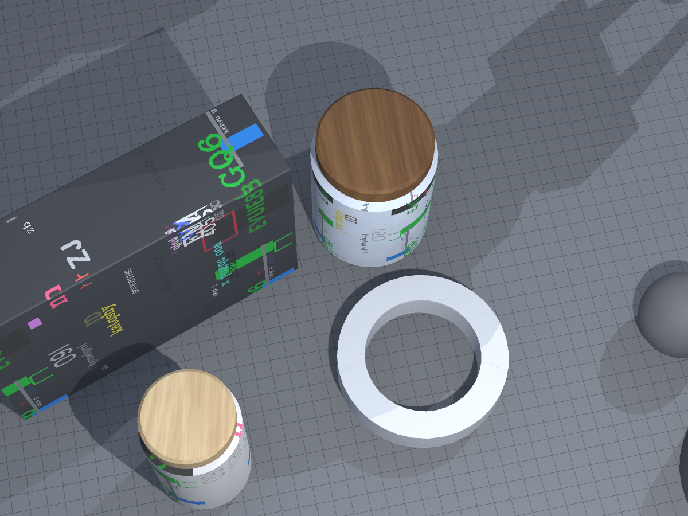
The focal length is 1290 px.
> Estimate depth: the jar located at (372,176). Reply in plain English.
About 78.2 cm from the camera.
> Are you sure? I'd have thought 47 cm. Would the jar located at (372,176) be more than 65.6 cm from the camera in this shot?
Yes.
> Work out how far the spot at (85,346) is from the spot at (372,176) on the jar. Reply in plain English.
They're about 20.5 cm apart.
